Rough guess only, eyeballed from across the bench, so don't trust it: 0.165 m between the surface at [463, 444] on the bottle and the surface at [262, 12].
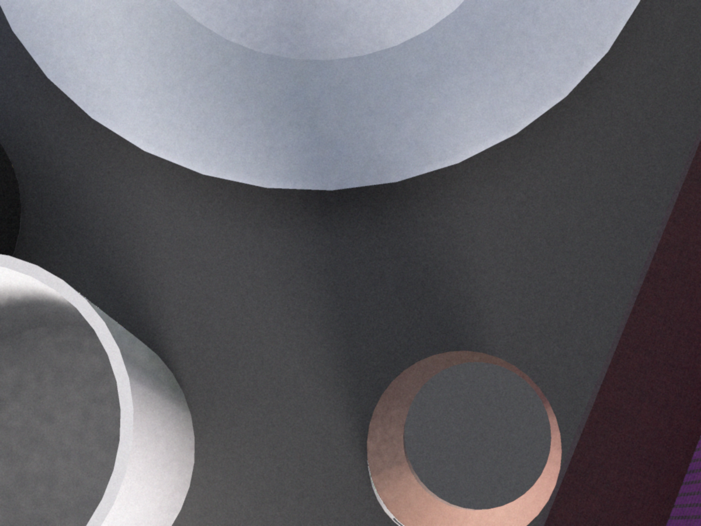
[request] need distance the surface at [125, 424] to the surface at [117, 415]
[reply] 0.092 m.
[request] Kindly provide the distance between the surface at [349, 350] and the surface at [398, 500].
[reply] 0.106 m.
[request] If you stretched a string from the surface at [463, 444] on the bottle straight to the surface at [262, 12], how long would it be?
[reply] 0.202 m.
